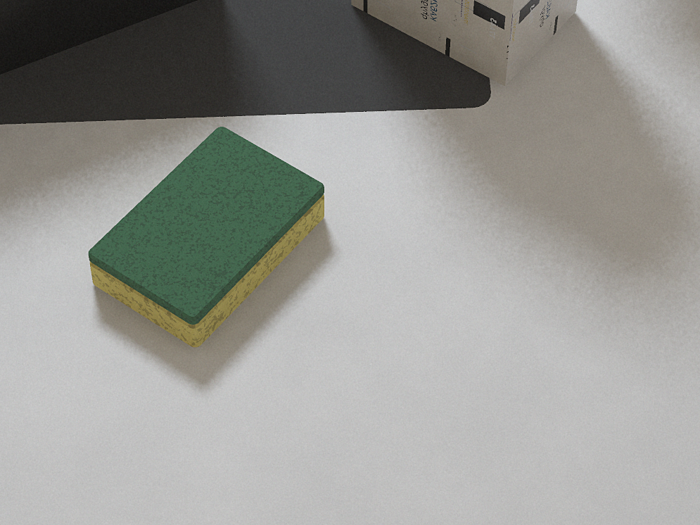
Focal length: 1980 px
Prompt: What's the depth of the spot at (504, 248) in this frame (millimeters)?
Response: Around 971 mm.

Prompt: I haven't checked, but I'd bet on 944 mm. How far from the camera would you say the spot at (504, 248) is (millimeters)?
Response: Around 971 mm.

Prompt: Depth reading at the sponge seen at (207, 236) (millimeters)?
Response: Around 943 mm.

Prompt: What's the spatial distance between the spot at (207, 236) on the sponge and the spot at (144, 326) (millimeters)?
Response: Around 52 mm.

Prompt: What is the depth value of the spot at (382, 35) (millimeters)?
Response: Around 1059 mm.

